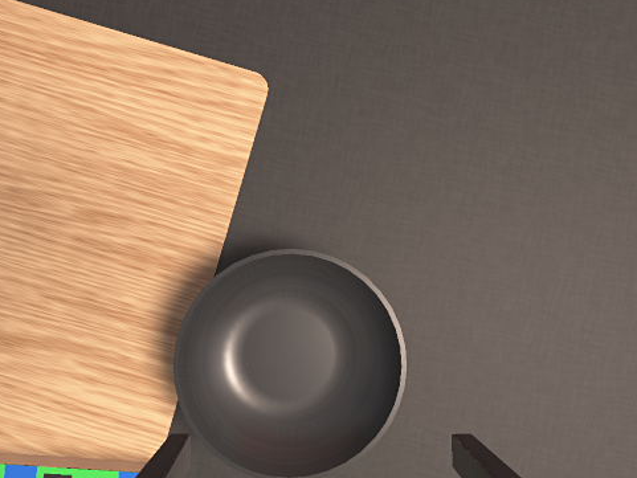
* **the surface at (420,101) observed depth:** 304 mm
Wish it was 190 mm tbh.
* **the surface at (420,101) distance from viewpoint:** 304 mm
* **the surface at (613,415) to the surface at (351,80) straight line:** 292 mm
